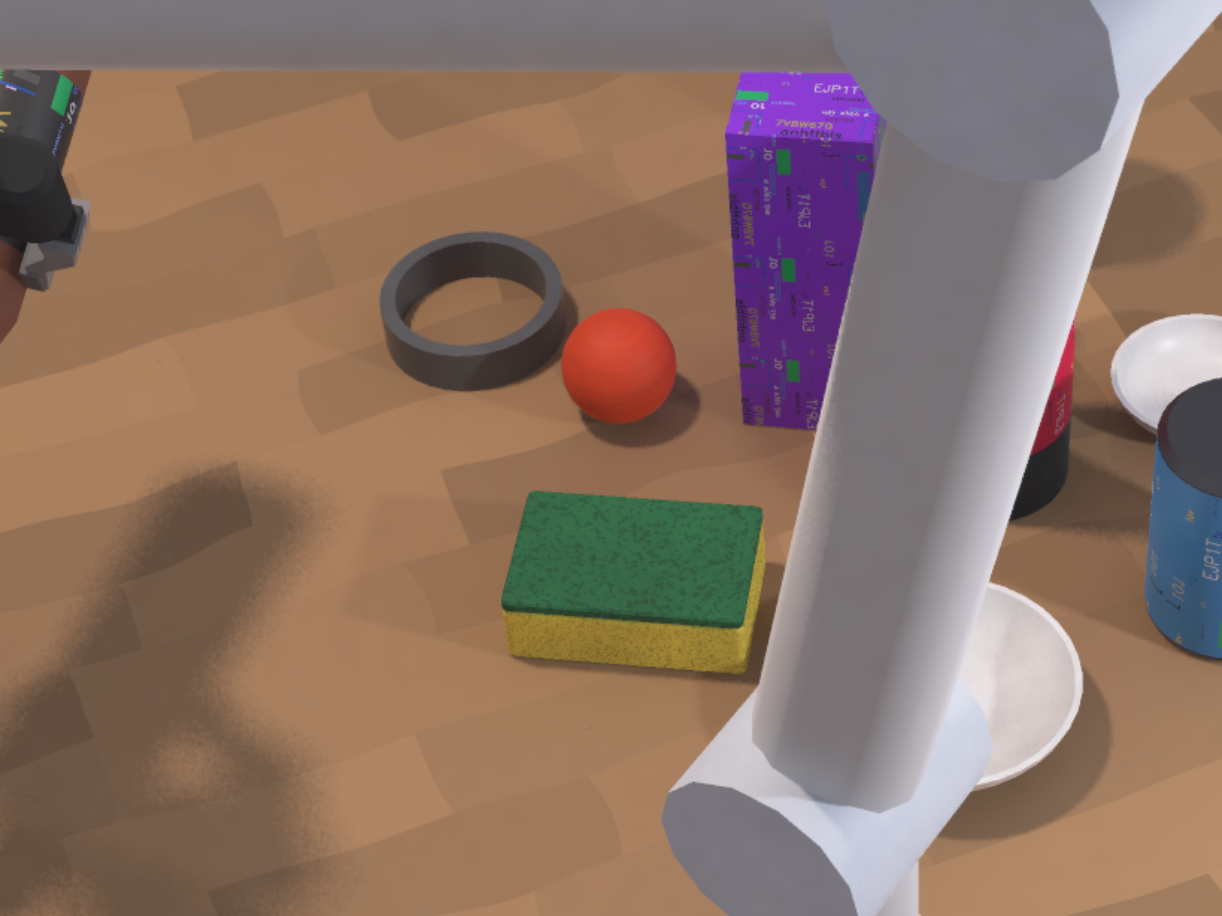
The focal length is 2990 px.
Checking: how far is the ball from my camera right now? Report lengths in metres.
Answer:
~1.41 metres
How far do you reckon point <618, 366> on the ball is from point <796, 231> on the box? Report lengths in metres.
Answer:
~0.12 metres
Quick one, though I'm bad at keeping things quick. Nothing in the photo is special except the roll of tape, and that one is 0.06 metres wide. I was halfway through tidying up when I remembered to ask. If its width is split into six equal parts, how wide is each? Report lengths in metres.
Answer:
0.01 metres
